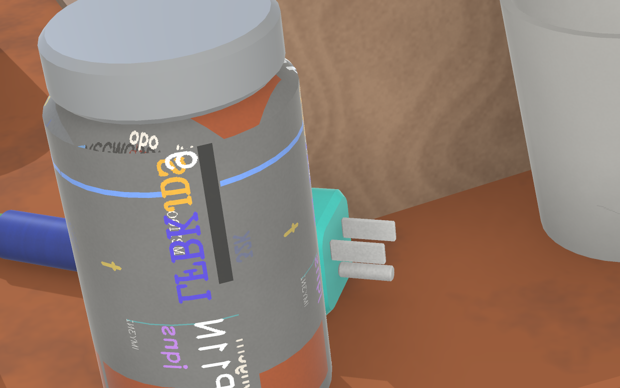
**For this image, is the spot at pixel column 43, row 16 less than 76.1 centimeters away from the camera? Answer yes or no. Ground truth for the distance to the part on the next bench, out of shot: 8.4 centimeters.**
Yes

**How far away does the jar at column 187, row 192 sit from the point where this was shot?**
29.7 centimeters

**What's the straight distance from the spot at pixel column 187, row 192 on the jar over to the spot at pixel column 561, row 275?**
14.9 centimeters

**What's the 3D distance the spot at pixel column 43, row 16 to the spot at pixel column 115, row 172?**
36.2 centimeters

